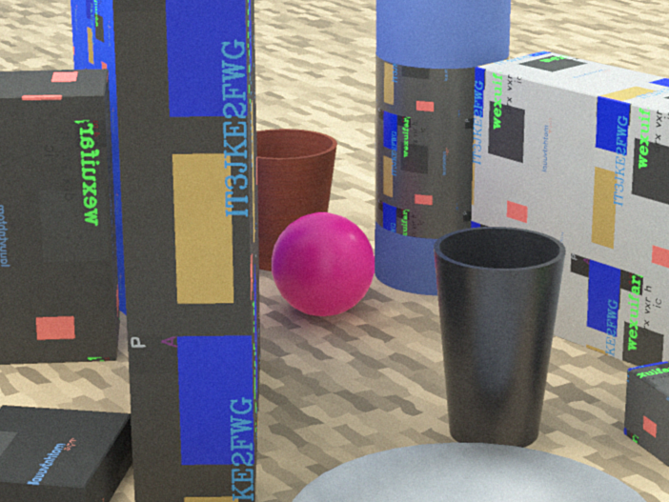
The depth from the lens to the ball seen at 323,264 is 110 centimetres.
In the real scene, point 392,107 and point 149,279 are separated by 34 centimetres, point to point.
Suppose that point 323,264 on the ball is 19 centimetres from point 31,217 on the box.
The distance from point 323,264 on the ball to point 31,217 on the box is 19 centimetres.
